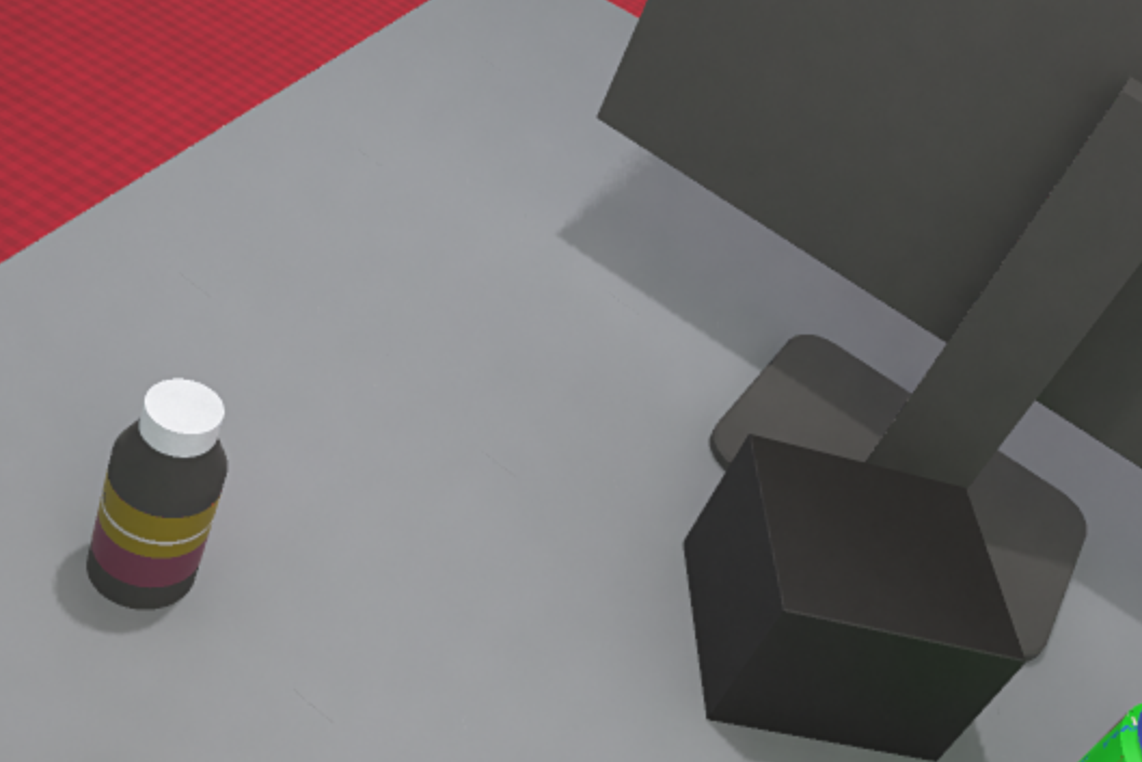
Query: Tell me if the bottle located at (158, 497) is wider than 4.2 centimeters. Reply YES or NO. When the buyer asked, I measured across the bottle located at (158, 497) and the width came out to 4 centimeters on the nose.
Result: NO.
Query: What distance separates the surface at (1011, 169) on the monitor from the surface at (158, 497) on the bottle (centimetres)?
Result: 41.5 centimeters.
